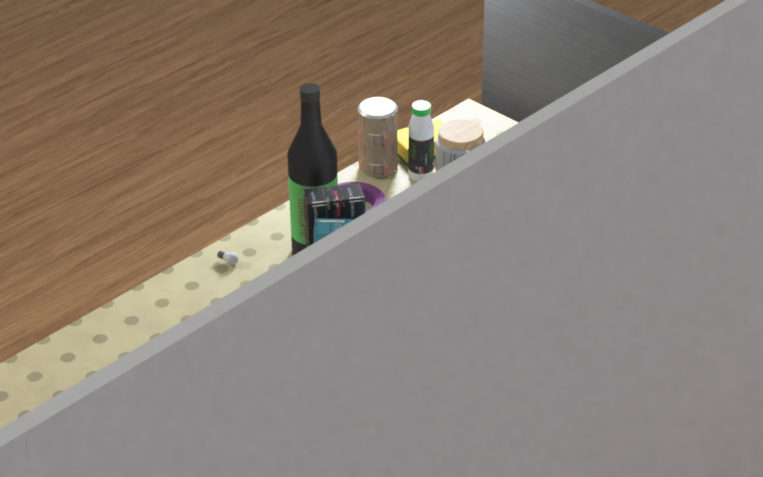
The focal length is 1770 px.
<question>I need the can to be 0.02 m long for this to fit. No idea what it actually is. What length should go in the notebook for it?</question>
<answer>0.13 m</answer>
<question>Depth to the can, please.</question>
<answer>2.92 m</answer>
